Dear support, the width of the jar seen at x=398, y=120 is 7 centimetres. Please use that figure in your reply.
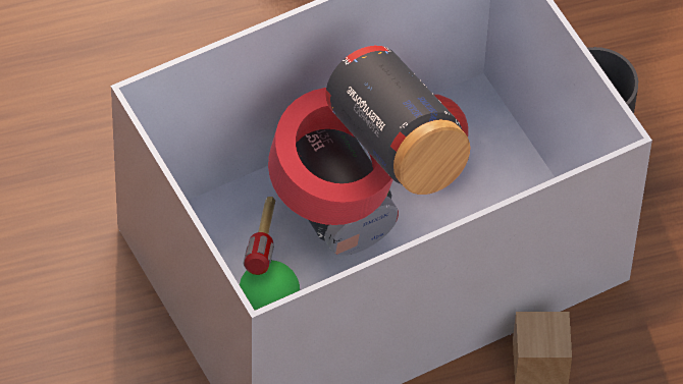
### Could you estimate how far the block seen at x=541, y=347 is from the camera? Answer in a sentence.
The distance from the camera to the block seen at x=541, y=347 is 304 centimetres.

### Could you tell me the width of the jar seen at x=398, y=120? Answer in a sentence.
The jar seen at x=398, y=120 has a width of 7 centimetres.

